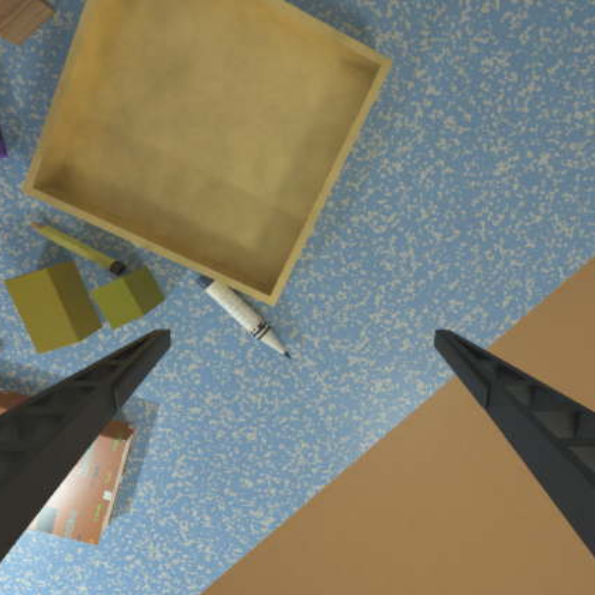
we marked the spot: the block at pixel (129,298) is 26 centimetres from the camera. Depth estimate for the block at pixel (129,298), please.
26 centimetres

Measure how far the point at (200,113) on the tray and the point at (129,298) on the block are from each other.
14.6 centimetres

